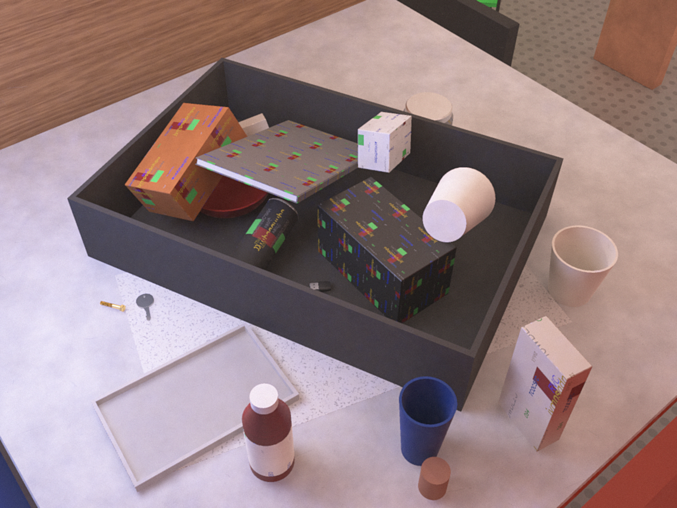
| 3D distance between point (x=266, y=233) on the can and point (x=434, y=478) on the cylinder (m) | 0.418 |
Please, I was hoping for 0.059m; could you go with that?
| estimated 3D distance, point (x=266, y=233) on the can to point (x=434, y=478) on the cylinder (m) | 0.418 |
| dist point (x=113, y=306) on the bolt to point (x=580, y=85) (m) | 2.064 |
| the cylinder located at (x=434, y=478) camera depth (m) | 0.834 |
